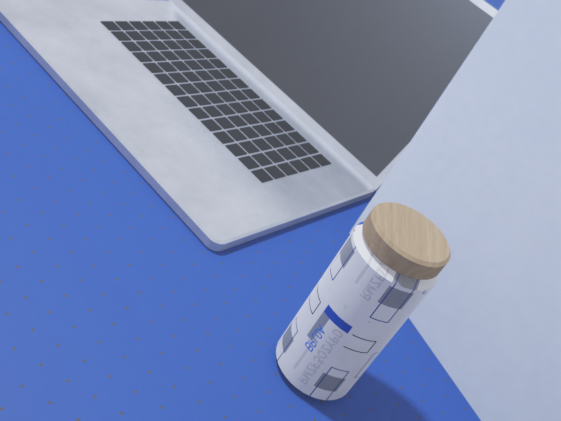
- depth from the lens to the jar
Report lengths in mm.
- 429 millimeters
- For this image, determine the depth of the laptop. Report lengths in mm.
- 763 millimeters
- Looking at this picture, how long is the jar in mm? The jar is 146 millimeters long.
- 146 millimeters
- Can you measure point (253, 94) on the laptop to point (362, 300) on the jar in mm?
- 389 millimeters
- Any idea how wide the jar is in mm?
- 59 millimeters
